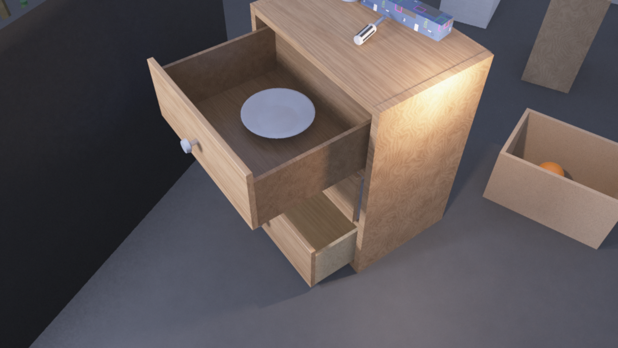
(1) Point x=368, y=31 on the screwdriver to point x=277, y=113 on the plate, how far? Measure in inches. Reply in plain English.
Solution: Estimated: 10 inches.
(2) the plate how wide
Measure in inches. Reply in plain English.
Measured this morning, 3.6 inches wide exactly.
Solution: No need to estimate: it's 3.6 inches.
